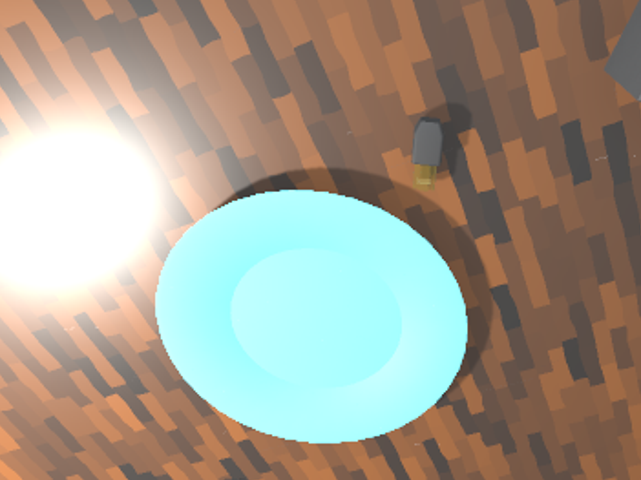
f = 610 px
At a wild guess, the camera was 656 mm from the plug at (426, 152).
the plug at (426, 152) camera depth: 315 mm.
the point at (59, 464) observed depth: 484 mm.
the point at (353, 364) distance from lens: 398 mm.
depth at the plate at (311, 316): 386 mm.
